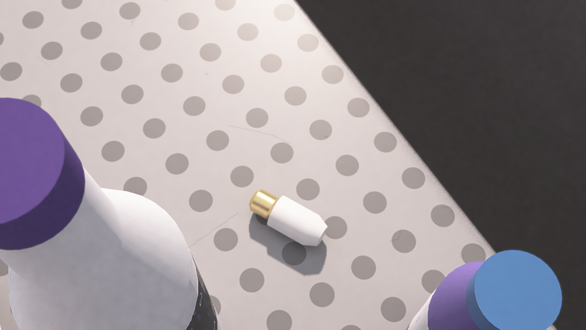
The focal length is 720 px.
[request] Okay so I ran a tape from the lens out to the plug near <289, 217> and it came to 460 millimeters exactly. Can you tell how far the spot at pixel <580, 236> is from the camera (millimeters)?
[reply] Approx. 632 millimeters.
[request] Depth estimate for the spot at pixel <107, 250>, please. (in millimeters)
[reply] Approx. 237 millimeters.
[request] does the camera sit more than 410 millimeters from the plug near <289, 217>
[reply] Yes.
